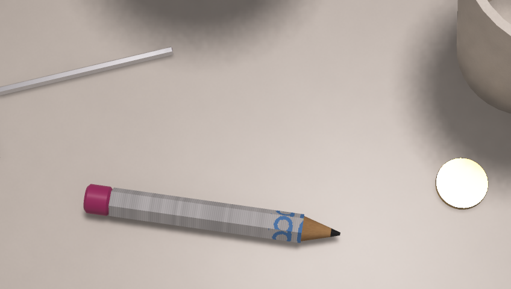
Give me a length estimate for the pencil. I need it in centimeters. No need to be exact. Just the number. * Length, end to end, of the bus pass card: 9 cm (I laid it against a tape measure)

9

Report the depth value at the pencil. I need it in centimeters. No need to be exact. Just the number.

49

